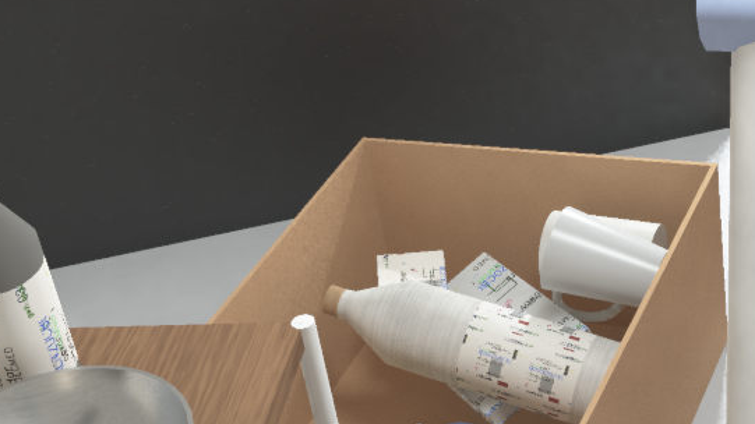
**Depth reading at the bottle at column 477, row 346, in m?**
approximately 1.52 meters

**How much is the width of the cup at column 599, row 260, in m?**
approximately 0.07 meters

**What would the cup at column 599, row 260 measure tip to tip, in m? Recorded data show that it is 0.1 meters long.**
0.1 meters

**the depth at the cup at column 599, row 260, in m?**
approximately 1.51 meters

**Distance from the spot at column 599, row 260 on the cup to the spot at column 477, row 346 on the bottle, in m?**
approximately 0.14 meters

